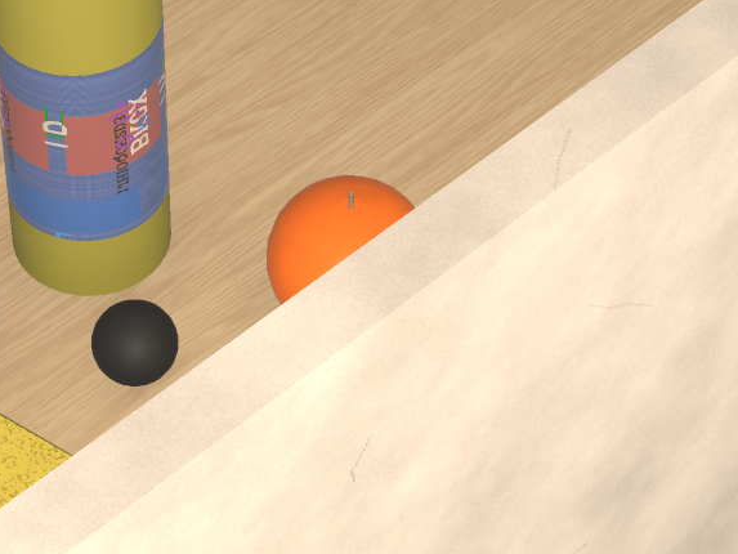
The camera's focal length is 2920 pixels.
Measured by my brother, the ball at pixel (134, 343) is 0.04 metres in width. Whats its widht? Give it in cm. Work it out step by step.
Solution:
Physical span = 4.0 cm (given)
No estimate is needed, so the answer is 4.0 cm.
